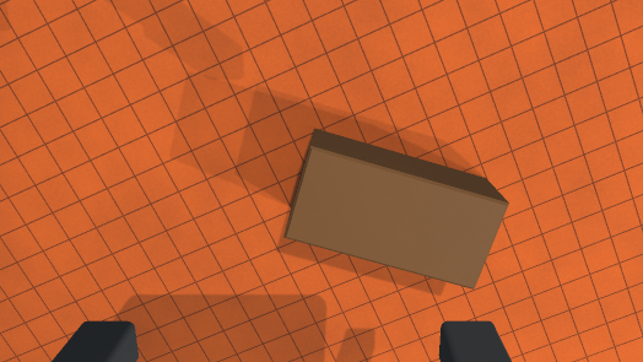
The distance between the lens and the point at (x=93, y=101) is 18.5 centimeters.
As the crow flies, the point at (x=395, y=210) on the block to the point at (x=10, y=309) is 15.6 centimeters.
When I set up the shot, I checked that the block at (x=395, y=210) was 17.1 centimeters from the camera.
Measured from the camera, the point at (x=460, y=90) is 18.9 centimeters away.
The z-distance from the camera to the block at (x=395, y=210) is 17.1 centimeters.
